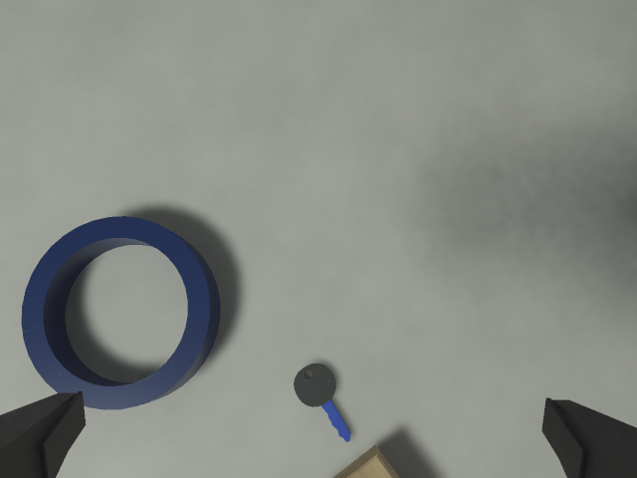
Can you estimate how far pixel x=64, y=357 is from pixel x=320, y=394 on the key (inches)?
The Euclidean distance from pixel x=320, y=394 on the key to pixel x=64, y=357 measures 5.4 in.
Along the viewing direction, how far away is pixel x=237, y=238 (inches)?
The distance between the lens and pixel x=237, y=238 is 13.1 in.
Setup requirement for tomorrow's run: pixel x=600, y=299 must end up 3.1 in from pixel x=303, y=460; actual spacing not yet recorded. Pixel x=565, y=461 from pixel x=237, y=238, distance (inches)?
The distance from pixel x=565, y=461 to pixel x=237, y=238 is 9.3 in.
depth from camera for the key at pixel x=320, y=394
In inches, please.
The z-distance from the camera to the key at pixel x=320, y=394 is 12.4 in.
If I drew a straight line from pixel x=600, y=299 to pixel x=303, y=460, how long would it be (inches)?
The 3D distance between pixel x=600, y=299 and pixel x=303, y=460 comes to 7.1 in.
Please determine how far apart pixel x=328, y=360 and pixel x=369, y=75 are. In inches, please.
Pixel x=328, y=360 and pixel x=369, y=75 are 6.5 in apart.
